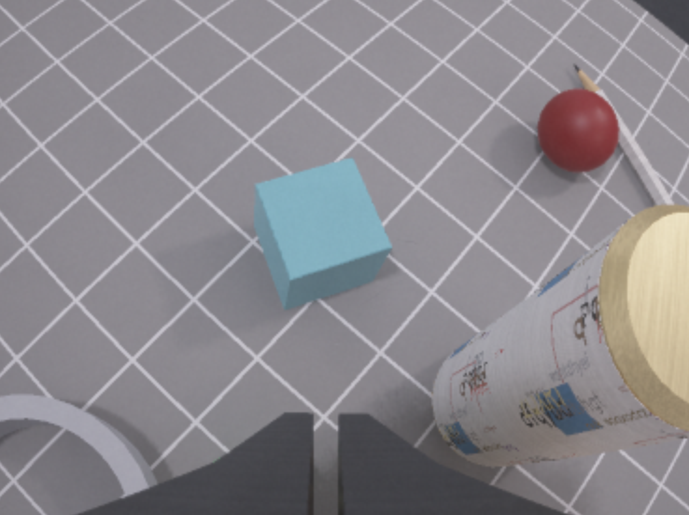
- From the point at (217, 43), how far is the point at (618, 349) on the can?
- ~241 millimeters
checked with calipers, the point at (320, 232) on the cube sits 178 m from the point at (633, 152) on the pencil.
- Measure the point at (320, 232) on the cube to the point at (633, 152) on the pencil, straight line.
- 178 m can't be right. It looks like about 178 millimeters.
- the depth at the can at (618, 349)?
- ~114 millimeters
